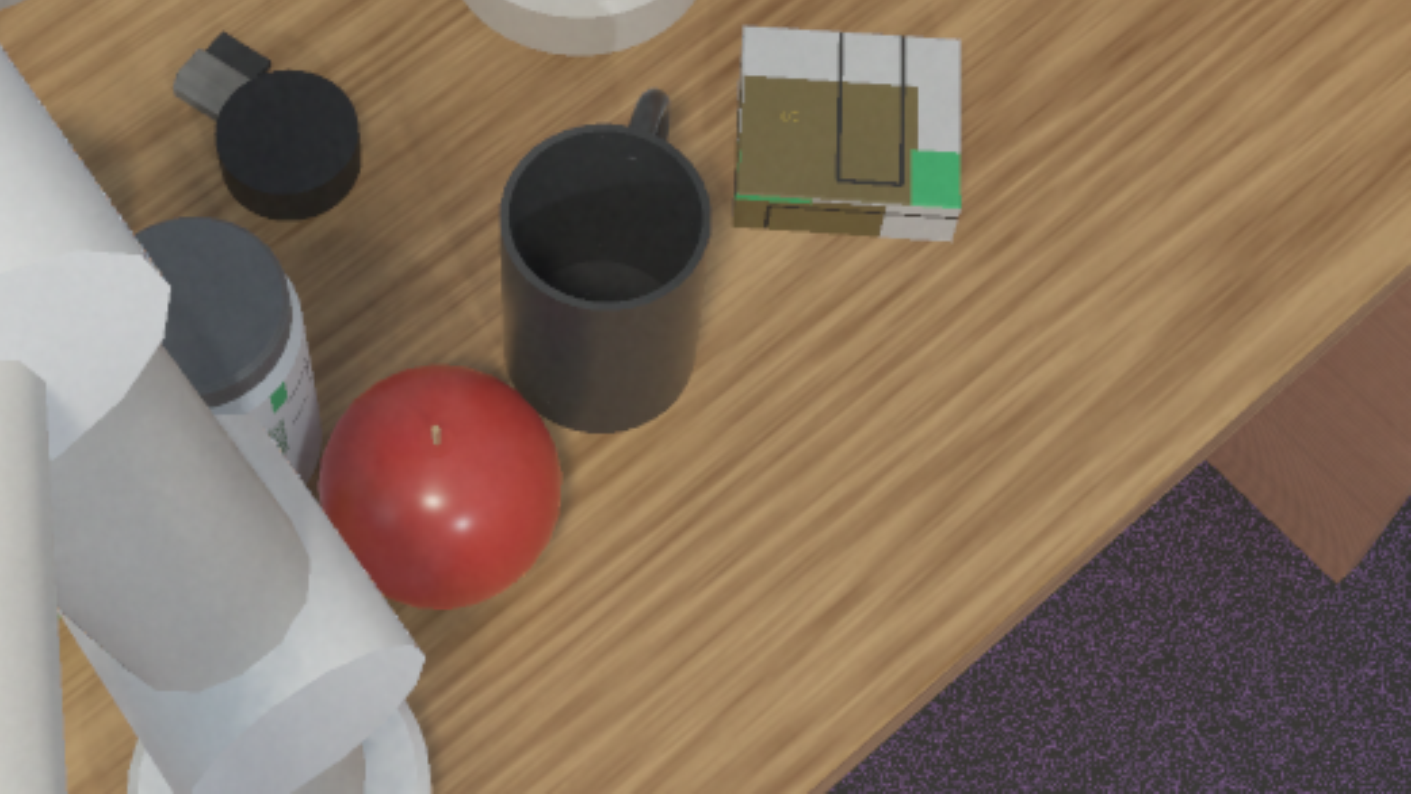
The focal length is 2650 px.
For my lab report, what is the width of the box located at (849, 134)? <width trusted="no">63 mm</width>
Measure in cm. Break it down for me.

Distance ≈ 97.3 cm
Edge pixels: (738, 126), (960, 140)
Span in pixels = √((960 - 738)² + (140 - 126)²) = 222 px
Real span = distance · span in pixels / focal length = 97.3 · 222 / 2650 = 8.2 cm
